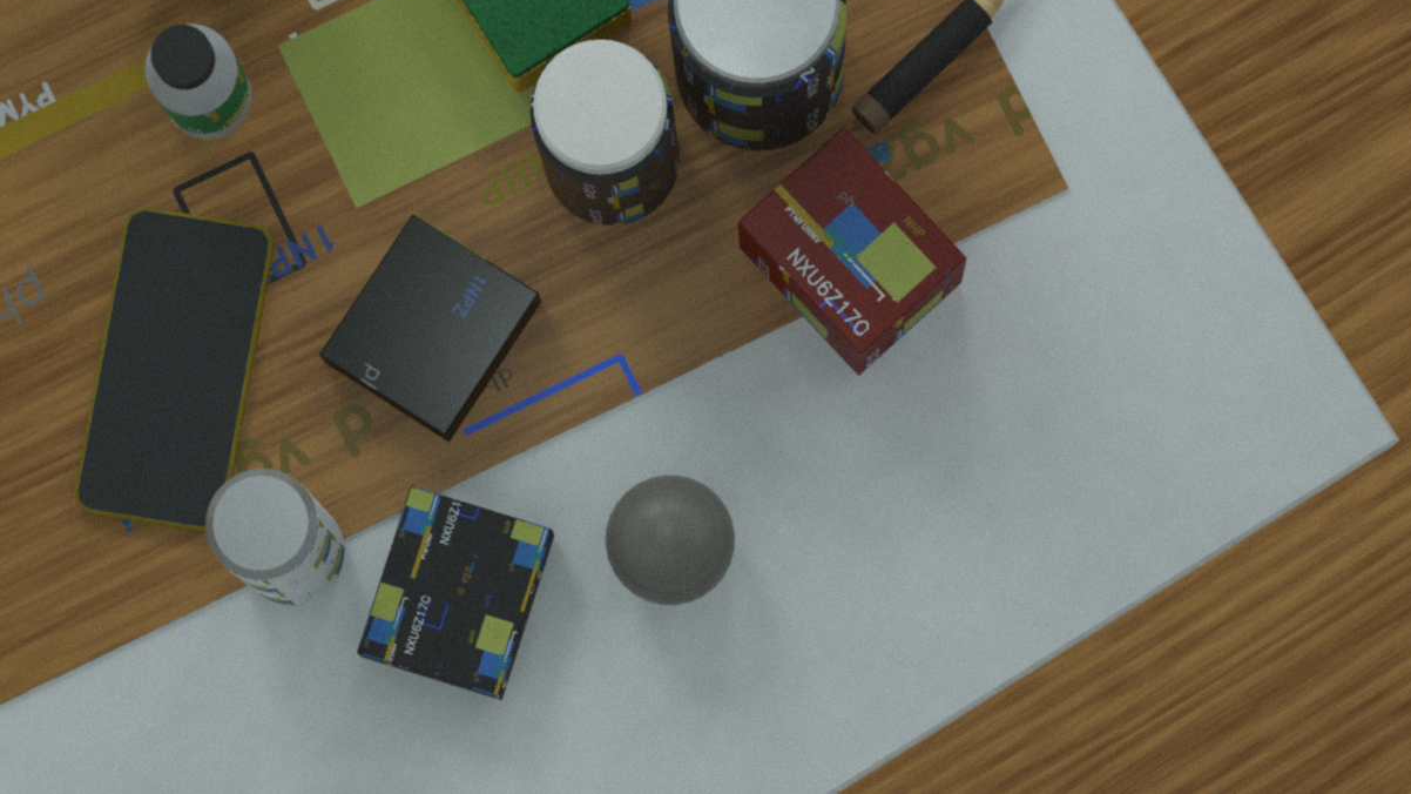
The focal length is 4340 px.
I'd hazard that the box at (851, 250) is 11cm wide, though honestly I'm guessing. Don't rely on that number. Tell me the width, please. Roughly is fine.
10cm.
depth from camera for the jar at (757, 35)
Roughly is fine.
207cm.
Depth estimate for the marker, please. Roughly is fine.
221cm.
